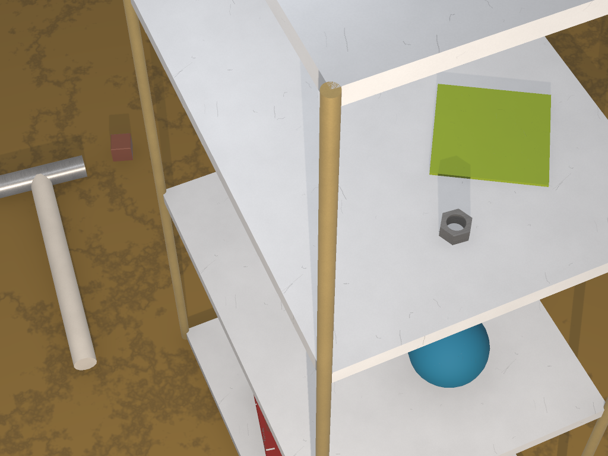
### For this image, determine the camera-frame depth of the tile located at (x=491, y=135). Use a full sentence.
The tile located at (x=491, y=135) has a depth from the camera of 82.6 centimetres.

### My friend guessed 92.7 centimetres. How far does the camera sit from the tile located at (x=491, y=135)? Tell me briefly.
The depth of the tile located at (x=491, y=135) is 82.6 centimetres.

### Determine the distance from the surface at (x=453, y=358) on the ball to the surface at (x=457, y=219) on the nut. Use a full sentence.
A straight line from the surface at (x=453, y=358) on the ball to the surface at (x=457, y=219) on the nut would be 20.7 centimetres long.

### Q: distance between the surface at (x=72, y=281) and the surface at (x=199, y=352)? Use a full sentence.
The 3D distance between the surface at (x=72, y=281) and the surface at (x=199, y=352) comes to 17 centimetres.

